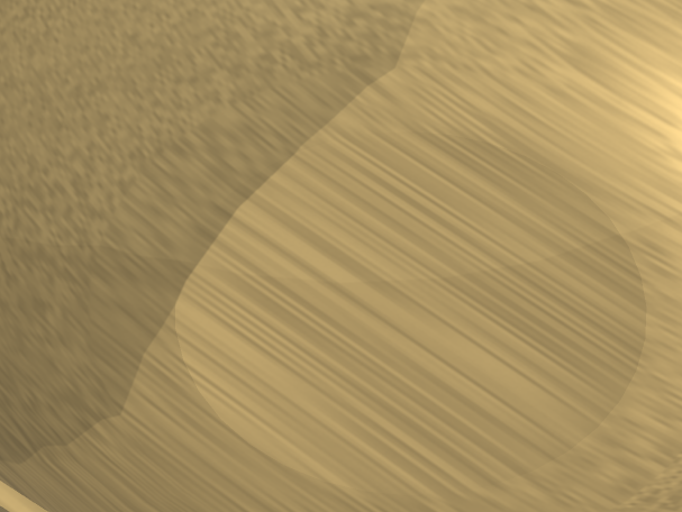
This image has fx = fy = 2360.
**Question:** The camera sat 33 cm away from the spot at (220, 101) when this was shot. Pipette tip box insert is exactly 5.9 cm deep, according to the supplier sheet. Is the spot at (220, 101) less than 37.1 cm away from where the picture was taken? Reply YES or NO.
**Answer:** YES.

